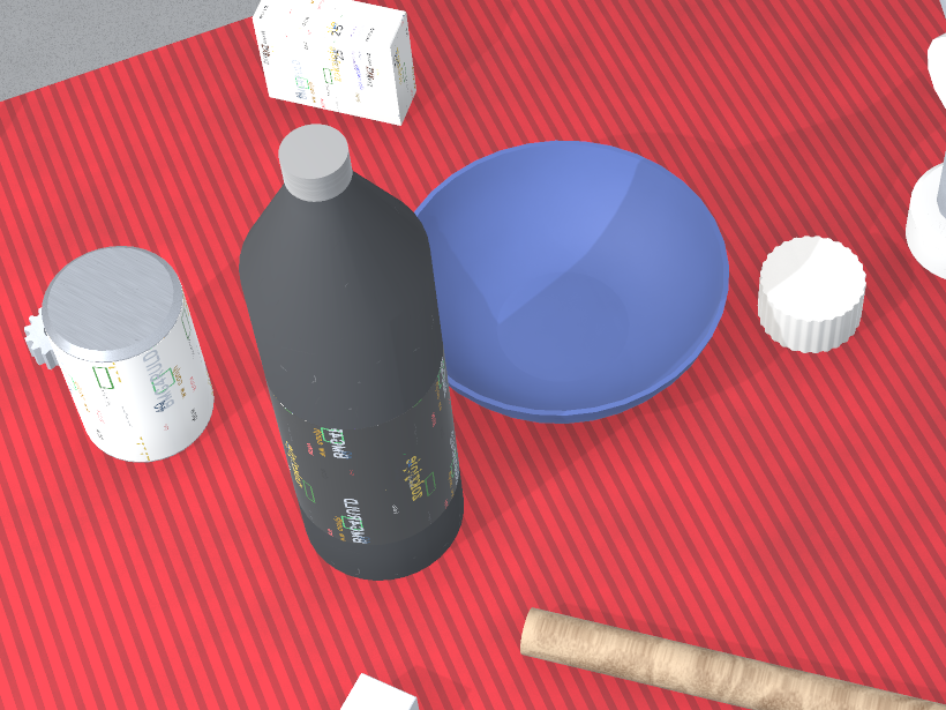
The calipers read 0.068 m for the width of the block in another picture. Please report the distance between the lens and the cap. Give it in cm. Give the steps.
Physical size ~ 5.8 cm
Edge pixels: (759, 286), (862, 302)
Size in pixels = sqrt((862 - 759)**2 + (302 - 286)**2) = 104 px
Focal length ~ 2180 px
Depth = focal length * physical size / size in pixels = 2180 * 5.8 / 104 = 121.6 cm
